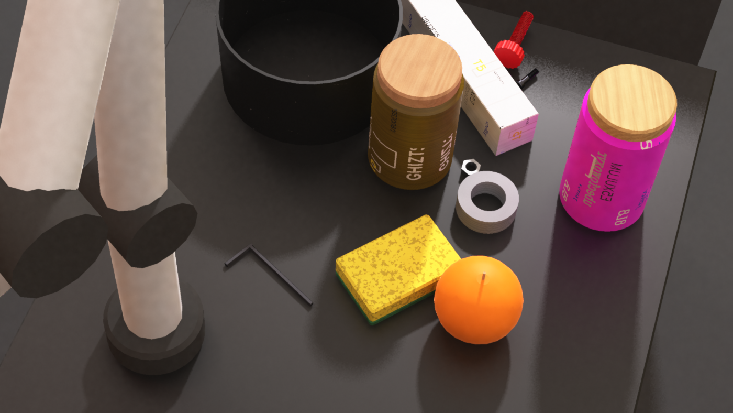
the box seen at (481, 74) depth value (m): 1.339
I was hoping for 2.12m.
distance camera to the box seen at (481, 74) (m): 1.339
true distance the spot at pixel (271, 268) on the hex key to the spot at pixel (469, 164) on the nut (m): 0.213
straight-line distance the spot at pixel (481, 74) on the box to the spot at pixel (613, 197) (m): 0.182
